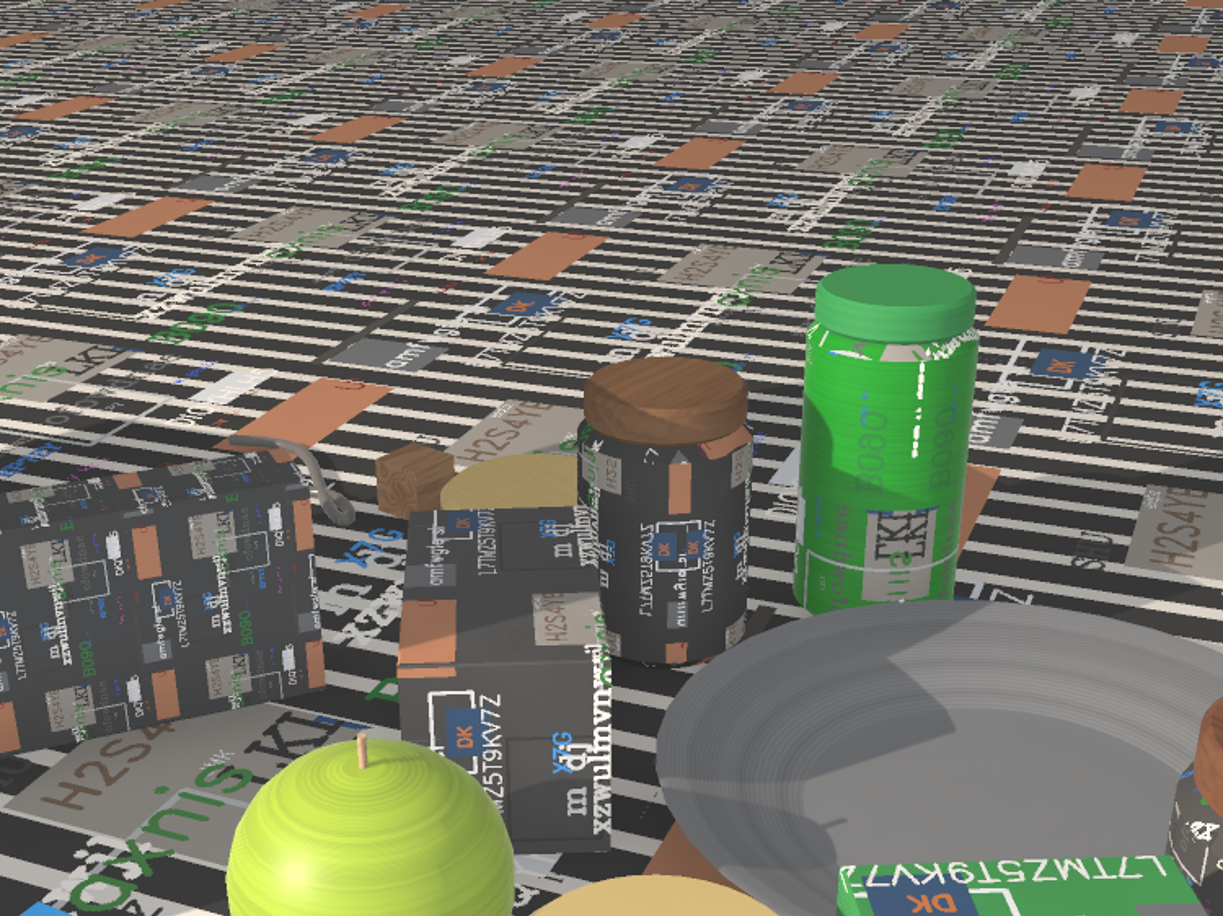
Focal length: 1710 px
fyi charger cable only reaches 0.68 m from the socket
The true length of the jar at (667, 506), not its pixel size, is 0.122 m.
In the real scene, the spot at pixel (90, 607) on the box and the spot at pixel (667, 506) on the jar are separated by 0.217 m, point to point.
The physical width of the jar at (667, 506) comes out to 0.062 m.
